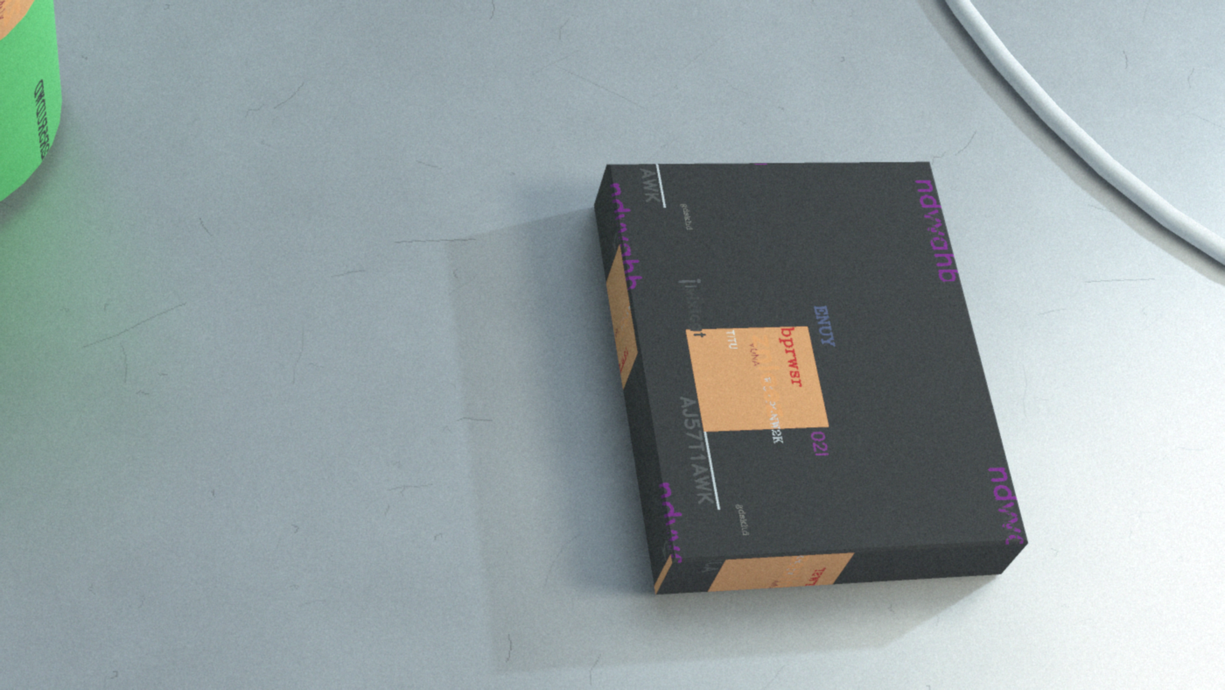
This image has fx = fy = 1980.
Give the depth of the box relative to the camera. 52.3 centimetres
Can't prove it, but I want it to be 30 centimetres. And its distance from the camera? 52.3 centimetres
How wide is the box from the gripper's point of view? 9.7 centimetres
